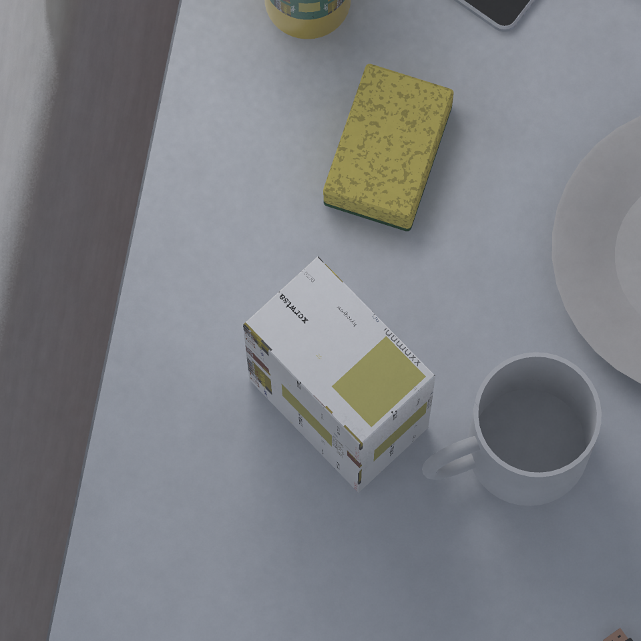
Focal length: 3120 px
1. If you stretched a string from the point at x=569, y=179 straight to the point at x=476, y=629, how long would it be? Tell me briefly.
About 0.31 m.
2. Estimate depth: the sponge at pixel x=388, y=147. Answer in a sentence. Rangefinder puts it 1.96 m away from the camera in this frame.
That's 1.96 m.
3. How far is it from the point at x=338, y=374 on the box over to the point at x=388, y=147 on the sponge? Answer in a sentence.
It comes to 0.21 m.
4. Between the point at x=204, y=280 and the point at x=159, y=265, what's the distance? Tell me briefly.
0.03 m
